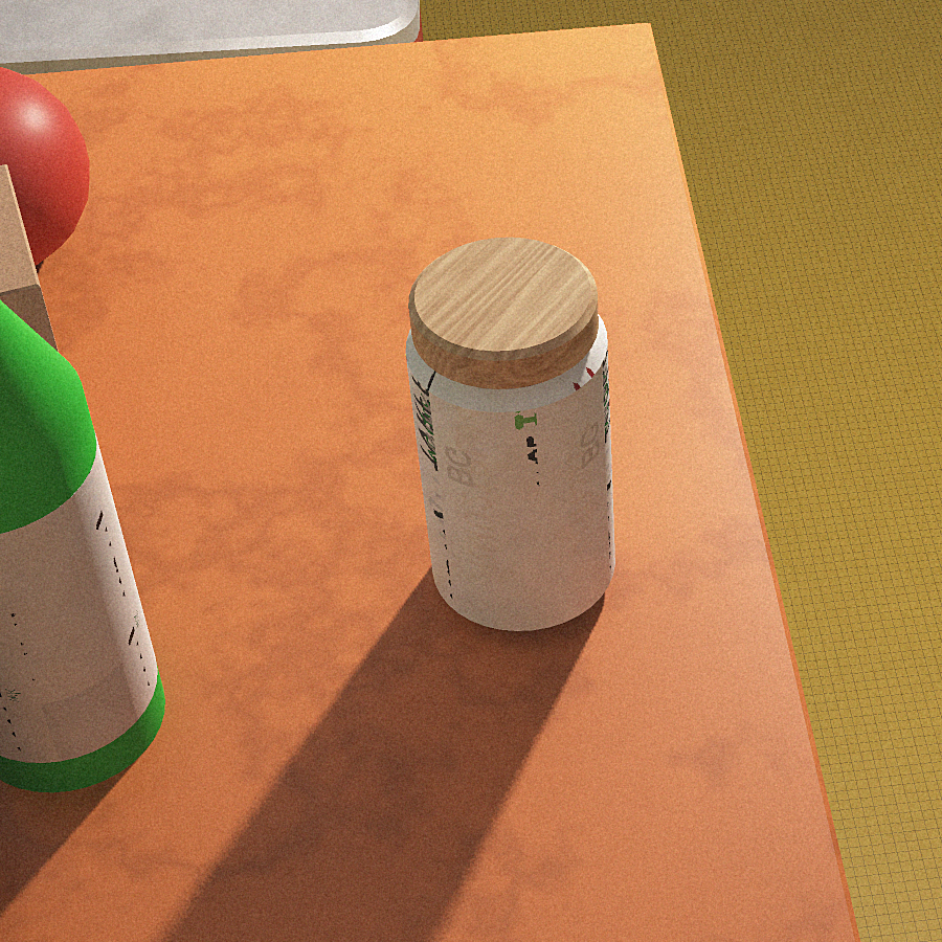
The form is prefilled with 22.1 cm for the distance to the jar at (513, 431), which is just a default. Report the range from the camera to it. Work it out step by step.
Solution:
Physical size: about 5.9 cm
Edges: (416, 437), (609, 430)
Apparent size = sqrt((609 - 416)^2 + (437 - 430)^2) = 193 px
Focal length: about 2160 px
Depth = focal length * physical size / apparent size = 2160 * 5.9 / 193 = 66.0 cm
